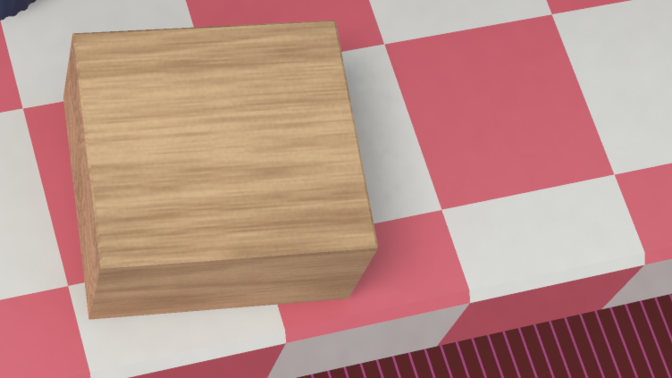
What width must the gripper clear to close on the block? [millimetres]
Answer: 55
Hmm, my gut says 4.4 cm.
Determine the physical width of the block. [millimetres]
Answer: 55
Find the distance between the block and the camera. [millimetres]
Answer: 326
